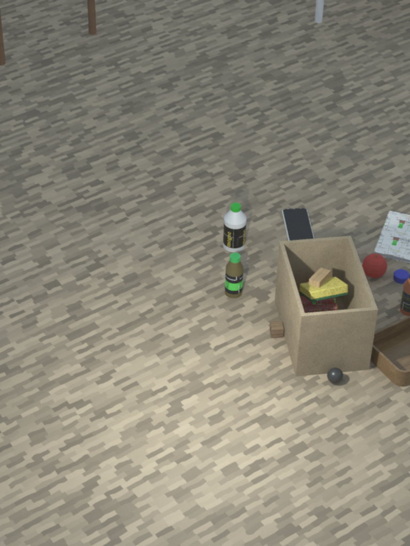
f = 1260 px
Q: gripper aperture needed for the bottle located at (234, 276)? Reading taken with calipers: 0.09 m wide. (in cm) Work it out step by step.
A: Physical size = 9.0 cm, as given
No estimate is needed, so the answer is 9.0 cm.
